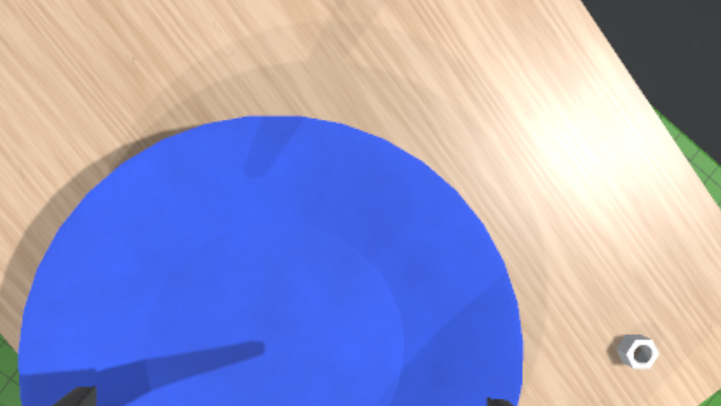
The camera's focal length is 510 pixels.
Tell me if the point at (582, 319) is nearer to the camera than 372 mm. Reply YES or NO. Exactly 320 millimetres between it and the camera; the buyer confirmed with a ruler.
YES
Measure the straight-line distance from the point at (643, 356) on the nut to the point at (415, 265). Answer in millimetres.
152 mm
